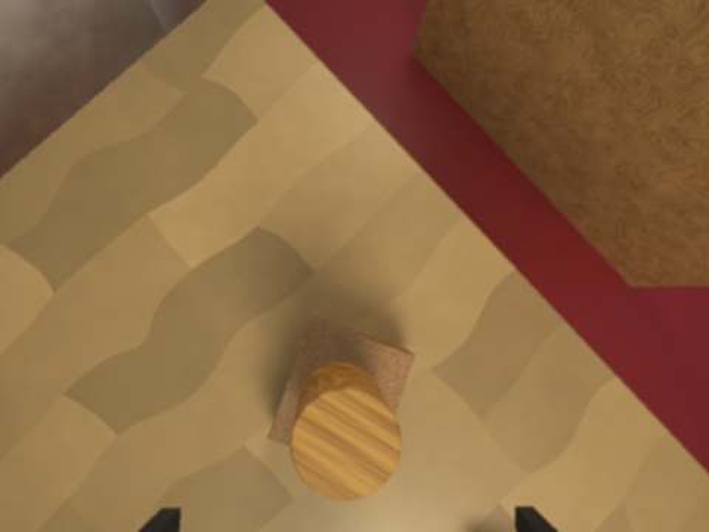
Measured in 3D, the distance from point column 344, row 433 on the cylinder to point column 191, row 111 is 269mm.
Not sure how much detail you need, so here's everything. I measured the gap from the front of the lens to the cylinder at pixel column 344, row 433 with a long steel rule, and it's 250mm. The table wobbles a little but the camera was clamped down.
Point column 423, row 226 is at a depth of 387mm.
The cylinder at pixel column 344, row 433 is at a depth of 250mm.
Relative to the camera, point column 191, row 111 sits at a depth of 380mm.
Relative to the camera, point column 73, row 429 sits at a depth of 363mm.
